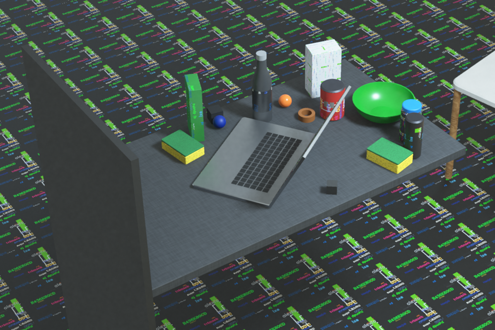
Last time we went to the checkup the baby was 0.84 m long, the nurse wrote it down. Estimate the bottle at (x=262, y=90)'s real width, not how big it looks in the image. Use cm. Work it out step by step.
Depth ≈ 339.0 cm
Opposite edges: (251, 86), (271, 86)
Apparent span = 271 - 251 = 20 px
Focal length ≈ 1150 px
Actual span = depth * apparent span / focal length = 339.0 * 20 / 1150 = 5.9 cm
